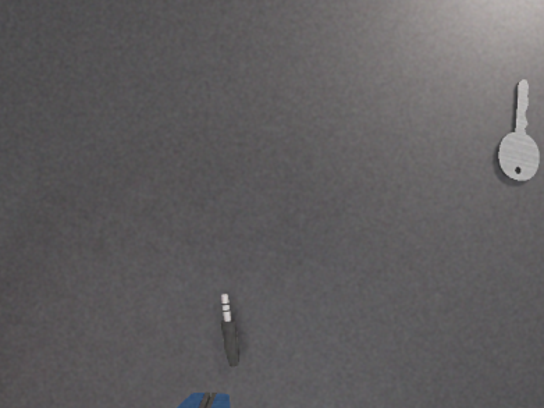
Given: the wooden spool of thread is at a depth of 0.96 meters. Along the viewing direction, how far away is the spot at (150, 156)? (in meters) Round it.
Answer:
0.21 meters
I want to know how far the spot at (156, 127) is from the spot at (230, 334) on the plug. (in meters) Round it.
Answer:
0.11 meters
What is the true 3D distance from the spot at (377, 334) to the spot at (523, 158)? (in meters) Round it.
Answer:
0.12 meters
